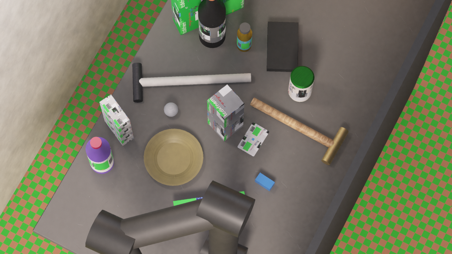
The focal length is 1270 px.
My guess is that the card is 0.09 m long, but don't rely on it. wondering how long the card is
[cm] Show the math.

Distance from the camera ~ 353.5 cm
Edges: (245, 151), (261, 126)
Size in the image = sqrt((261 - 245)**2 + (151 - 126)**2) = 30 px
True size = distance from the camera * size in the image / focal length = 353.5 * 30 / 1270 = 8.4 cm
